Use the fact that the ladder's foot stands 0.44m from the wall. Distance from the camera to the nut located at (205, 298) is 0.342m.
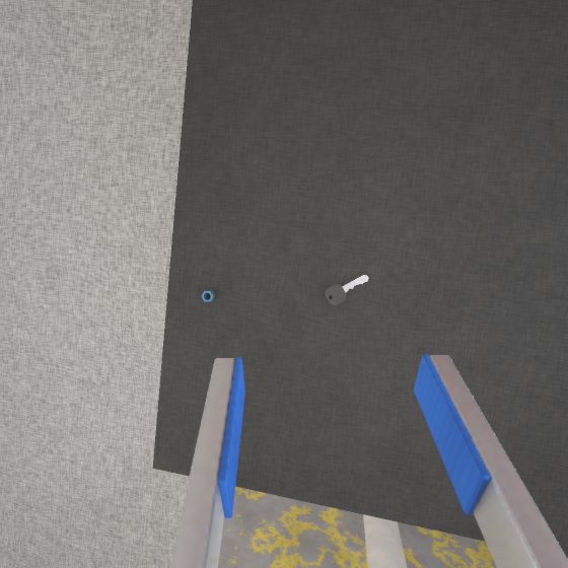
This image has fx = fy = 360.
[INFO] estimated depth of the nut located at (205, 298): 0.342m
